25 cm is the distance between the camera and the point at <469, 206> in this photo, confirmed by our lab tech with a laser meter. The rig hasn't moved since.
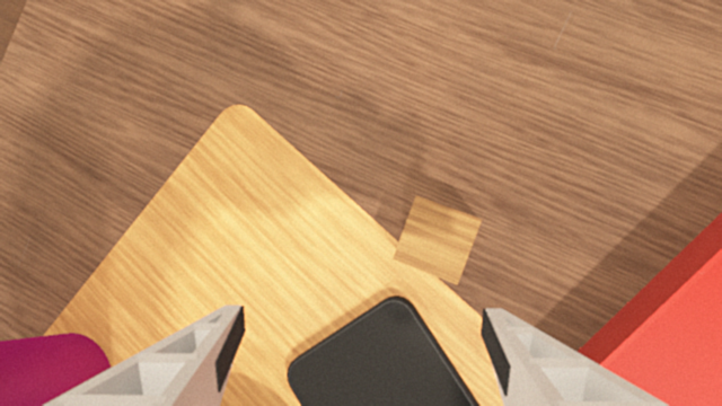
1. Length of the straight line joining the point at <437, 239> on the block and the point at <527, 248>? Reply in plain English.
Straight line: 5.3 cm.
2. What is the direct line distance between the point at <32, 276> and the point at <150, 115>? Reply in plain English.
I get 12.7 cm.
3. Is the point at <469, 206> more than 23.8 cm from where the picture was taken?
yes
